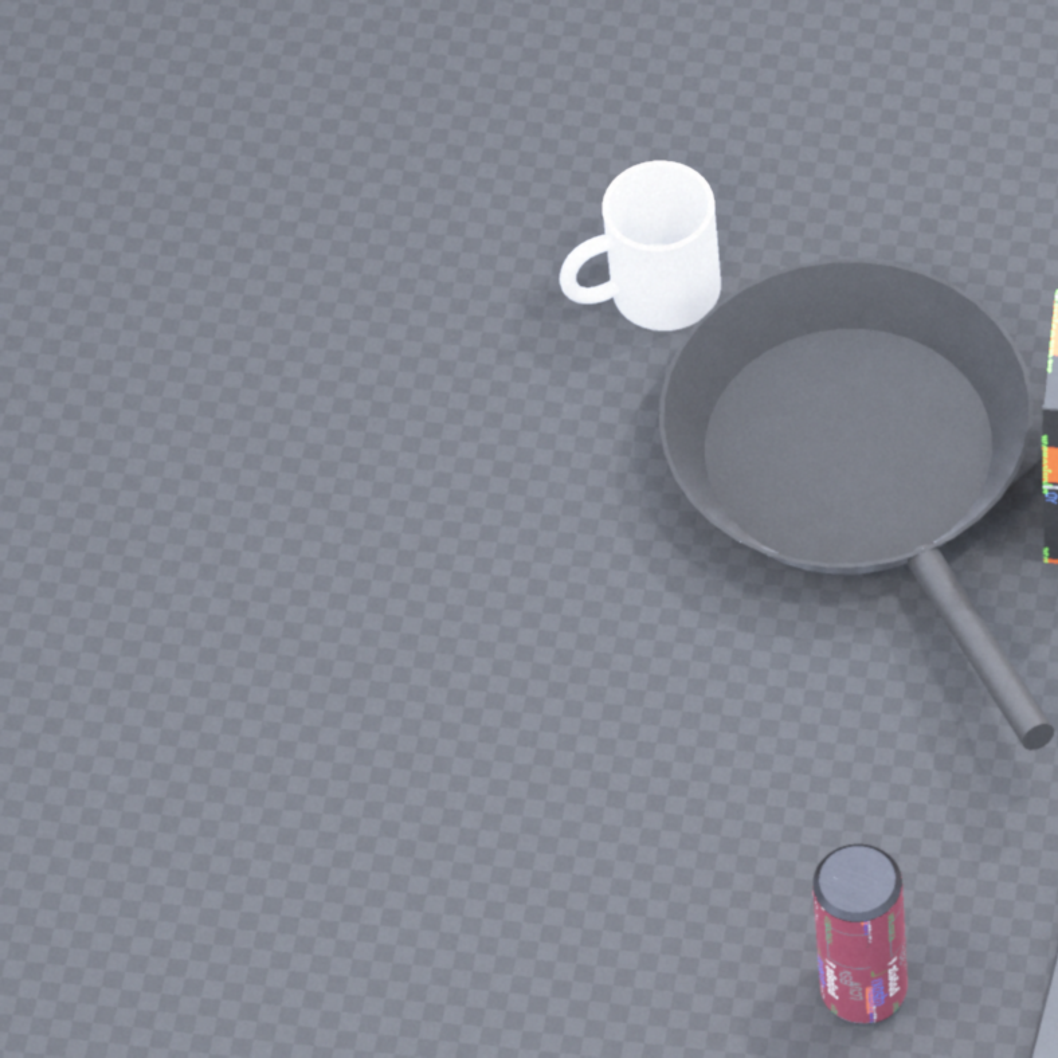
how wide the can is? Maybe 5 centimetres.
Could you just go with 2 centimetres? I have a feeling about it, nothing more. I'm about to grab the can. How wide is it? 5 centimetres
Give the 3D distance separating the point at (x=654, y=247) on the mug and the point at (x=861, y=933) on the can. Straight line: 54 centimetres.
